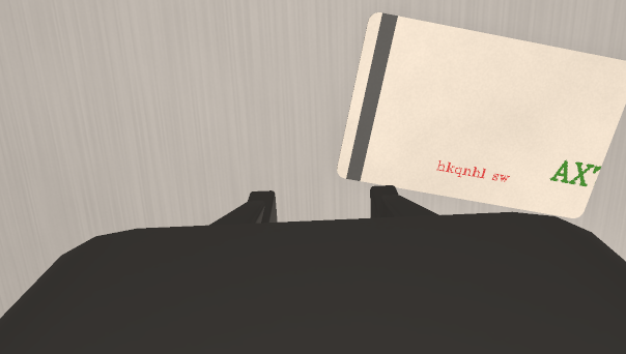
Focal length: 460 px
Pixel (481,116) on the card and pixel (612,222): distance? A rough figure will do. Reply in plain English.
Measured in 3D, the distance from pixel (481,116) on the card to pixel (612,222) is 6 cm.

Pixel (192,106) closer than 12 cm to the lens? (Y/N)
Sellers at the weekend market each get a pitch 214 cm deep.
N

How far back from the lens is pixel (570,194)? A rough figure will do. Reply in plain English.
The distance from the camera to pixel (570,194) is 16 cm.

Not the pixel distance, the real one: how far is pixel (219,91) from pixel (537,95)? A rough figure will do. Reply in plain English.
Pixel (219,91) and pixel (537,95) are 10 cm apart.

